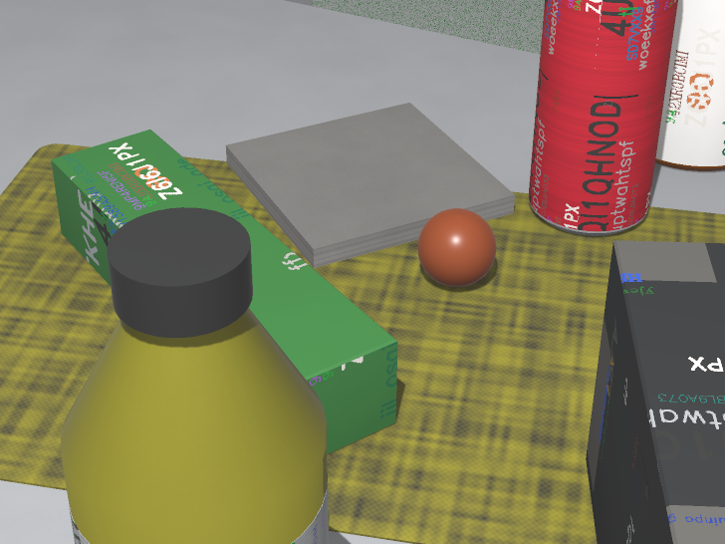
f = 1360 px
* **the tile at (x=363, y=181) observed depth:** 60.8 cm.
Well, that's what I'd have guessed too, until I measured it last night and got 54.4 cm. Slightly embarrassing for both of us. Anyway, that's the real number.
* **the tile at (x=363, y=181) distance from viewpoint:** 54.4 cm.
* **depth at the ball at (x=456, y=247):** 48 cm.
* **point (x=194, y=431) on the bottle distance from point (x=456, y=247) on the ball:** 23.7 cm.
